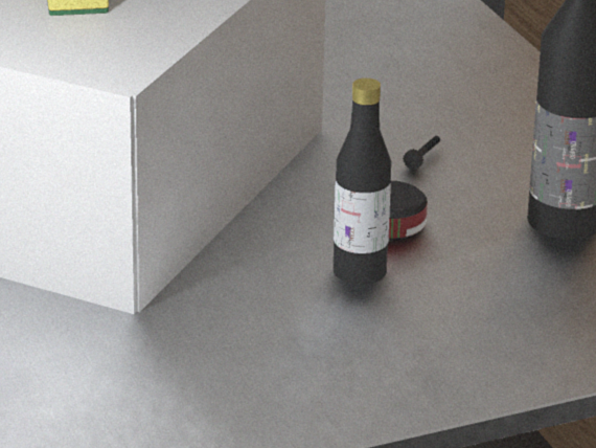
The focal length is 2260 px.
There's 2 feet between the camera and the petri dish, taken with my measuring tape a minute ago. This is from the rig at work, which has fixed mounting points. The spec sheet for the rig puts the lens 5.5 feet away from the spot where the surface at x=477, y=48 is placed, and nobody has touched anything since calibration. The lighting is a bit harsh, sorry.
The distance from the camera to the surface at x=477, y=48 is 5.5 feet.
